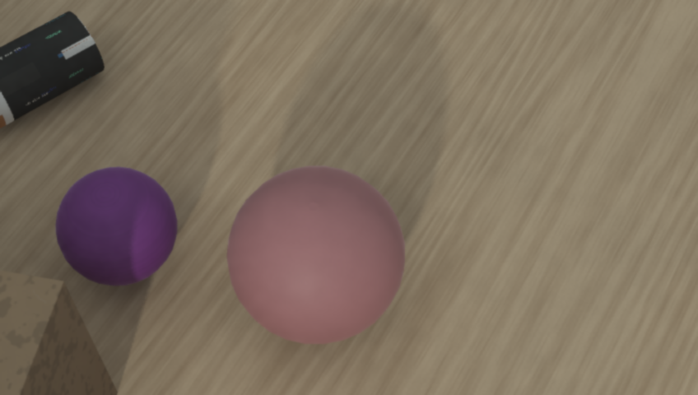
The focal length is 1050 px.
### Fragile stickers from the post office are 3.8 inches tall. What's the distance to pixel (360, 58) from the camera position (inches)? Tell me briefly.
About 16.4 inches from the camera.

